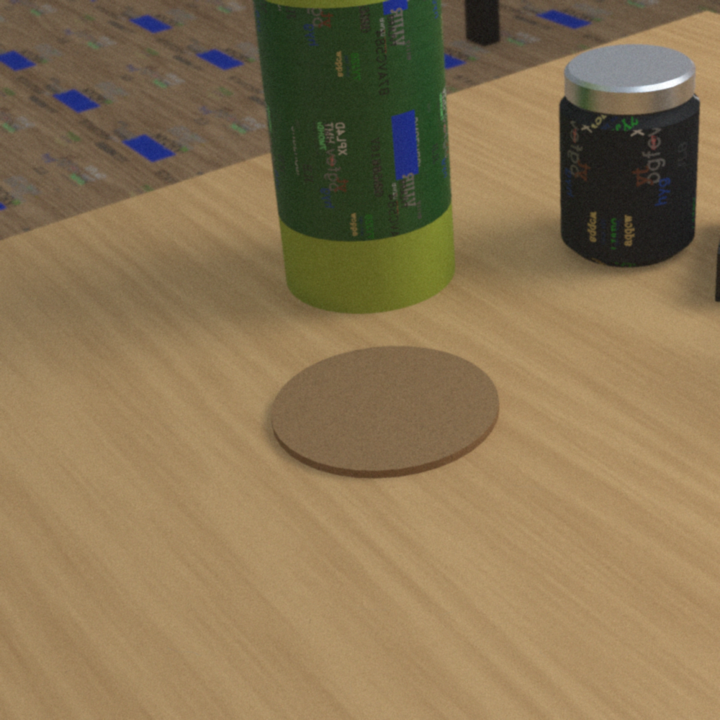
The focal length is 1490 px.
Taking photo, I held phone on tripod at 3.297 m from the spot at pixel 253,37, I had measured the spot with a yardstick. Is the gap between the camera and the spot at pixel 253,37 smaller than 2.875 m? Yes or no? no
